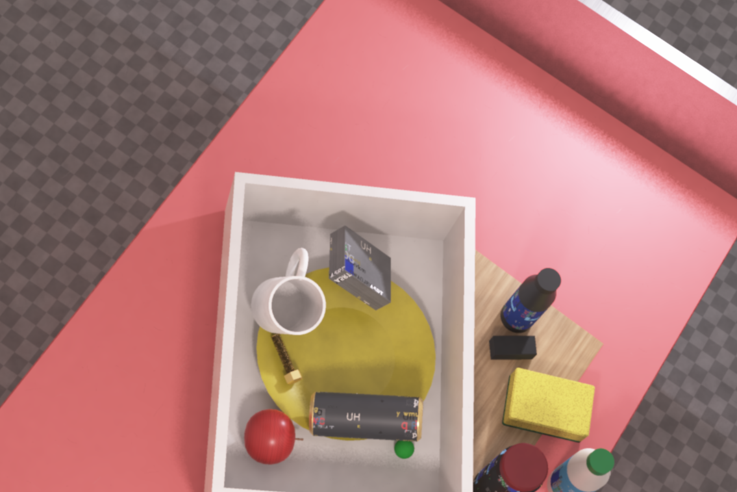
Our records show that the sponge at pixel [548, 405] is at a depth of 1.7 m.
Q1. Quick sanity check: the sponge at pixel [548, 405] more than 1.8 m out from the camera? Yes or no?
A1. no

